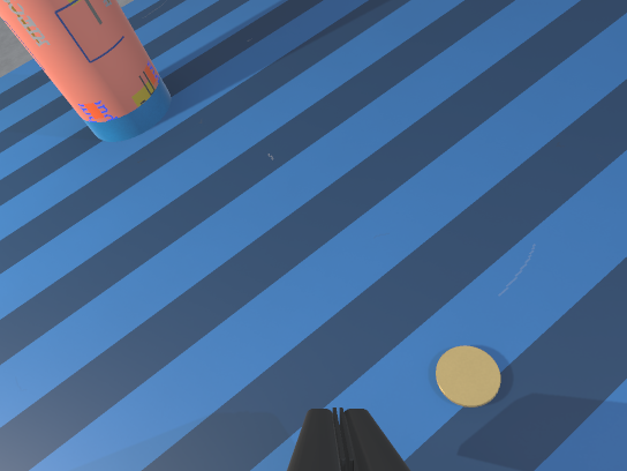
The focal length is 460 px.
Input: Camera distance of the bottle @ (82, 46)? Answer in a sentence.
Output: The camera is separated from the bottle @ (82, 46) by 9 inches.
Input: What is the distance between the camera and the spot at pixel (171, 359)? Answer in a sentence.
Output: The distance from the camera to the spot at pixel (171, 359) is 7 inches.
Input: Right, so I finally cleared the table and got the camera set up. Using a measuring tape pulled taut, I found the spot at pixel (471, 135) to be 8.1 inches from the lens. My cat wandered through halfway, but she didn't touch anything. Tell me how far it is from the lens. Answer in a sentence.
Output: Measured from the camera, the spot at pixel (471, 135) is 8.1 inches away.
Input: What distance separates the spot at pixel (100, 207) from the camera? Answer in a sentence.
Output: Seen from the camera, the spot at pixel (100, 207) lies at a depth of 9.3 inches.
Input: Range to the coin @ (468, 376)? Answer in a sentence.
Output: The distance between the lens and the coin @ (468, 376) is 5.6 inches.
